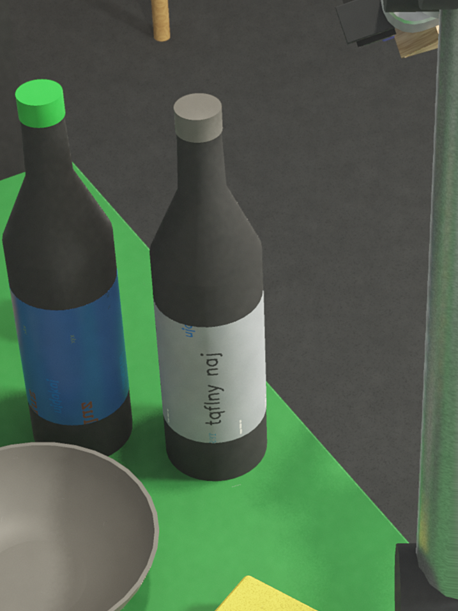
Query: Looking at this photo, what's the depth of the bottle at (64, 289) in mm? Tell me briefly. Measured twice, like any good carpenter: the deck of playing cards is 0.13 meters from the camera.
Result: Seen from the camera, the bottle at (64, 289) lies at a depth of 1091 millimeters.
